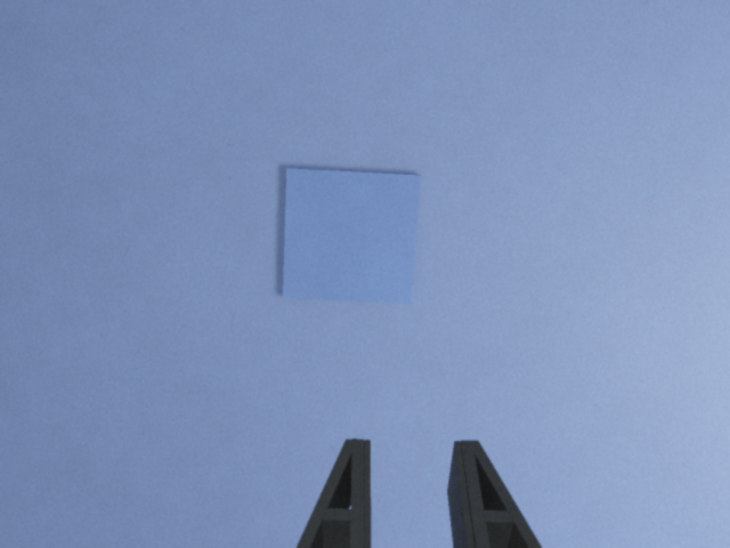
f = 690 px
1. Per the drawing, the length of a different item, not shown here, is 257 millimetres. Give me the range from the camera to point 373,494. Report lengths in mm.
336 millimetres
